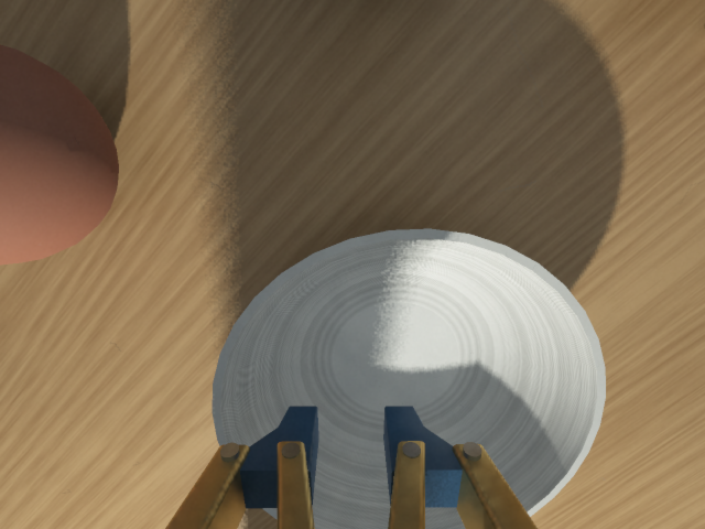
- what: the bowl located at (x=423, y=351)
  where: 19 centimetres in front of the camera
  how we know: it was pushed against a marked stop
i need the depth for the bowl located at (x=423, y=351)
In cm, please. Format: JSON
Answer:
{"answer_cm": 19}
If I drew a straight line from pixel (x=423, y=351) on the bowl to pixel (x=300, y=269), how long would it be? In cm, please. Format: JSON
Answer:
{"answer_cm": 8.8}
